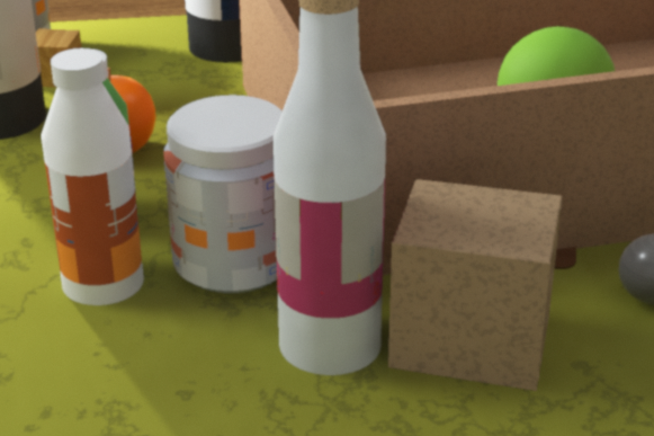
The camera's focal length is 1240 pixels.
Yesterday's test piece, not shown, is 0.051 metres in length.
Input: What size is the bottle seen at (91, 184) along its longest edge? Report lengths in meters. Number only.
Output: 0.16
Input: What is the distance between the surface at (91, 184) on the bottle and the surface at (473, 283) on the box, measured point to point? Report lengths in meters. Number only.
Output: 0.23
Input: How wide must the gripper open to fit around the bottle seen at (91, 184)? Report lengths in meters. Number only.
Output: 0.05
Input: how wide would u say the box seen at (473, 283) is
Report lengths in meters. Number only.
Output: 0.08
